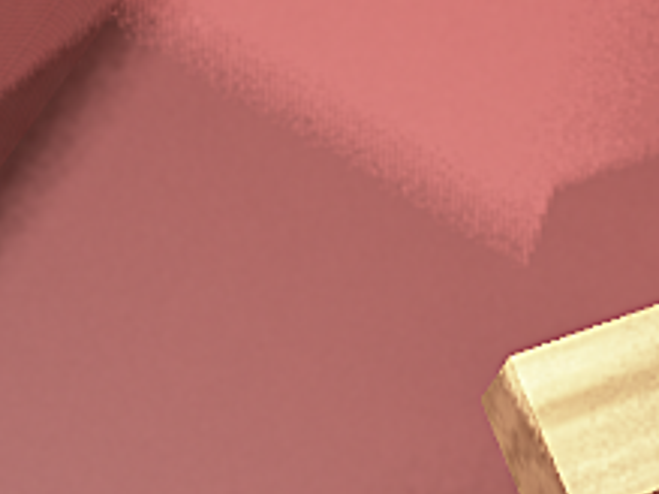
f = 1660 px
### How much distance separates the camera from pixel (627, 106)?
Roughly 292 mm

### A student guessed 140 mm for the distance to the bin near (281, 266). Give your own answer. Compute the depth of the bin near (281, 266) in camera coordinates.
Roughly 277 mm

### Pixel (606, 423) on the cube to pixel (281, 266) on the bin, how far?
Roughly 62 mm

